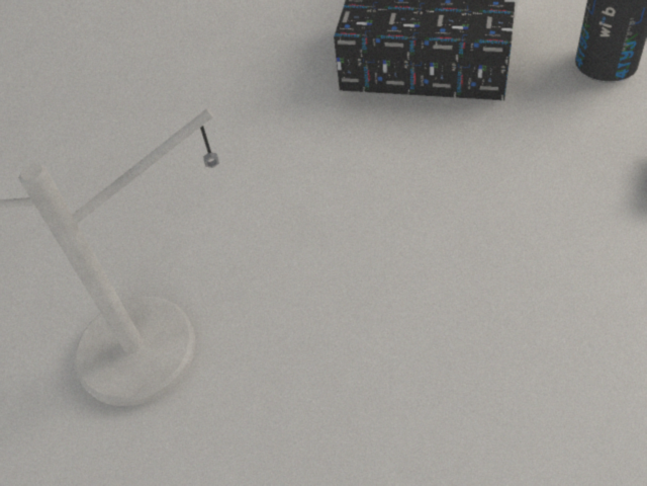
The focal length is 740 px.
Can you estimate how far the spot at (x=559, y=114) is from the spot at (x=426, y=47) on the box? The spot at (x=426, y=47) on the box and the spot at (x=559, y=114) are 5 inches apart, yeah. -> 5 inches
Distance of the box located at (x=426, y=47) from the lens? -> About 24.2 inches
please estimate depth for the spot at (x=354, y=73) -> About 25.7 inches
